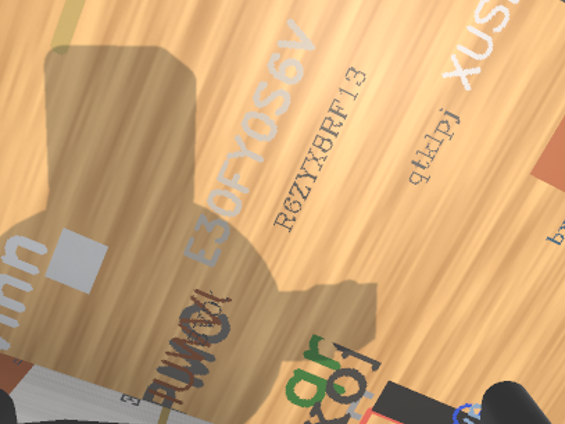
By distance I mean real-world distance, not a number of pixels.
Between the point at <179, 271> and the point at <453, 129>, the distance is 9.8 centimetres.
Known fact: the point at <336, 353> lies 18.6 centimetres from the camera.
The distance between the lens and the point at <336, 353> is 18.6 centimetres.
